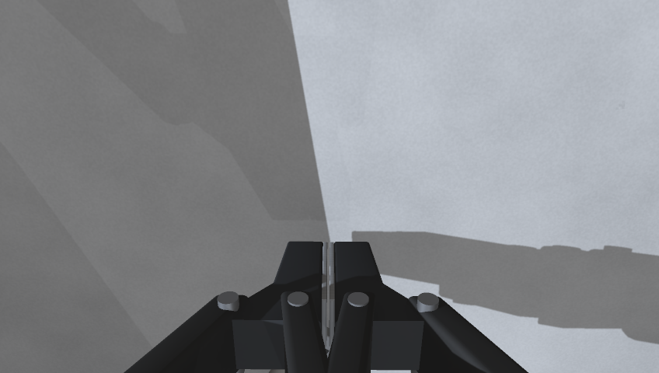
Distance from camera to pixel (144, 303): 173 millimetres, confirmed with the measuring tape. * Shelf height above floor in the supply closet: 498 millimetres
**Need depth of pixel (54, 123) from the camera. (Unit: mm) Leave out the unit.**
144

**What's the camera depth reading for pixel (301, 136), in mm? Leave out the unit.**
145

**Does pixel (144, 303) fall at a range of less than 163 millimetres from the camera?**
no

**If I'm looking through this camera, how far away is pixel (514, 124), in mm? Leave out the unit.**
143

